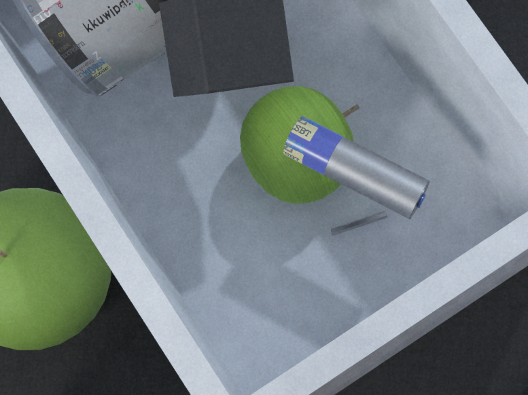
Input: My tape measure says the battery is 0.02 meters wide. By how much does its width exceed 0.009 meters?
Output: 0.011 meters
